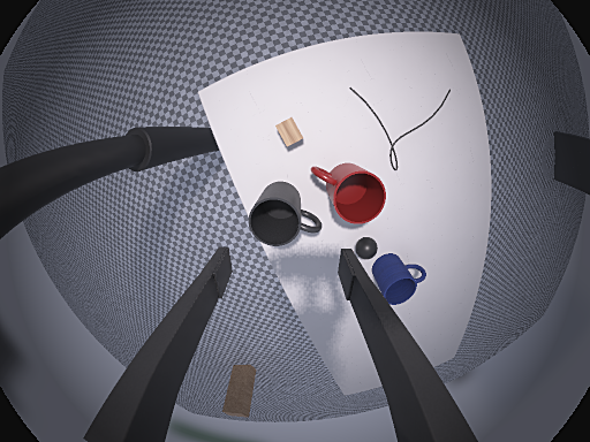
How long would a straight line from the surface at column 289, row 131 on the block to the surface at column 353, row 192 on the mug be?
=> 0.15m.
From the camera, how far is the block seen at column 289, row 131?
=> 0.293m.
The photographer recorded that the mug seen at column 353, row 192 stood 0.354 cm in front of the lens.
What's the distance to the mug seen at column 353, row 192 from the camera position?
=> 0.354 cm can't be right. It looks like about 0.354m.
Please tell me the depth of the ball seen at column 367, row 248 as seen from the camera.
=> 0.356m.
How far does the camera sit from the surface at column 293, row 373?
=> 1.882m.
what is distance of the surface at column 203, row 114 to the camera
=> 0.957m.
